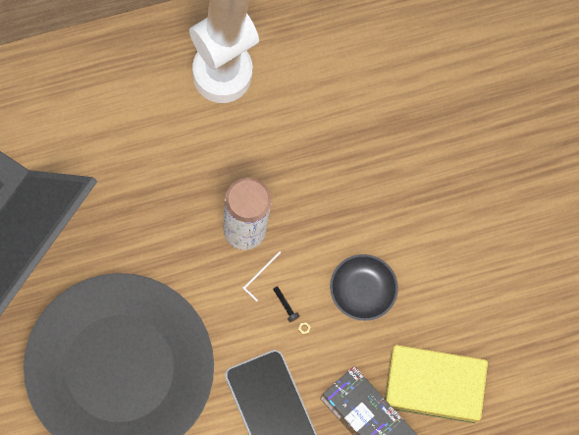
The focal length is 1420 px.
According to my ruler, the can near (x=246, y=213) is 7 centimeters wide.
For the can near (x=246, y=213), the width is 7 centimeters.
